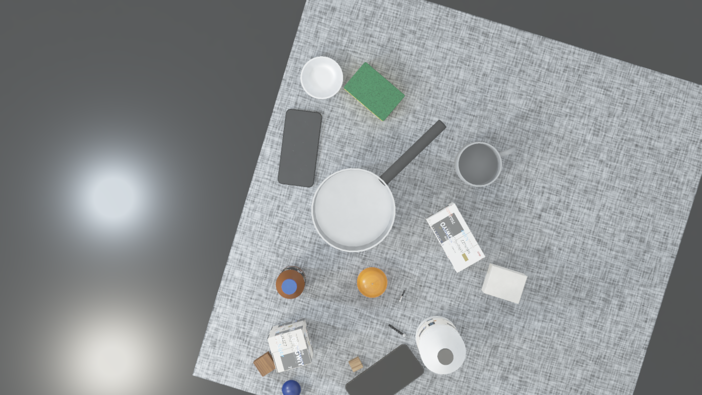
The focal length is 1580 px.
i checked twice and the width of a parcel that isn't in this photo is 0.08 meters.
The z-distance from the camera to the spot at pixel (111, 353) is 3.95 meters.
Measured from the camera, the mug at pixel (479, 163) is 3.28 meters away.
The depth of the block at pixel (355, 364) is 3.27 meters.
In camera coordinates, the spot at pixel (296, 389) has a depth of 3.26 meters.
